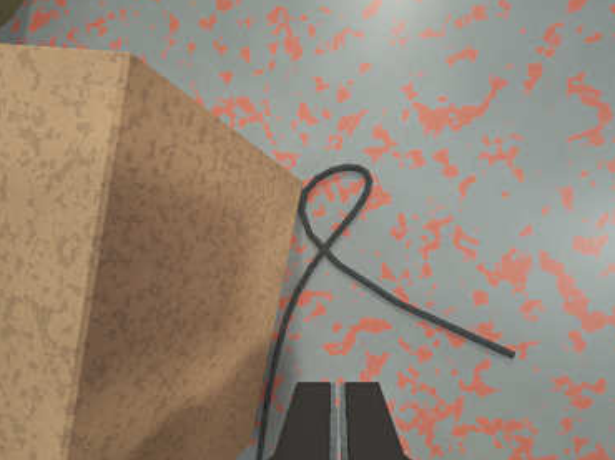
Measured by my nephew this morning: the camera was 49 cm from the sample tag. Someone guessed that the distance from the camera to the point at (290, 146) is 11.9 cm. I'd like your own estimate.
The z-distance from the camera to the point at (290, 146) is 14.1 cm.
